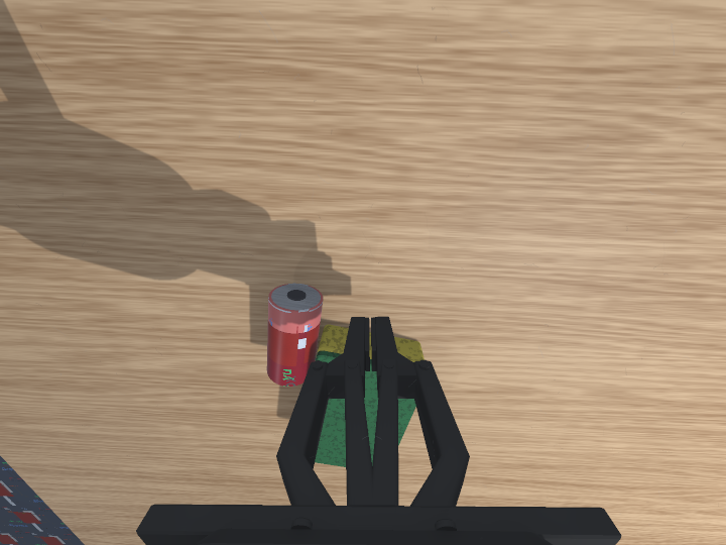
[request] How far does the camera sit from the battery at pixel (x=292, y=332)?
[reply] Around 6.1in.
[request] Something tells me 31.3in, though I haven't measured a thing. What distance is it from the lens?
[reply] Around 6.1in.
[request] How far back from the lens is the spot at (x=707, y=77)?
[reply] Around 4.9in.
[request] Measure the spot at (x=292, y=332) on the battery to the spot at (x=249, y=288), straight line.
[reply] Around 2in.
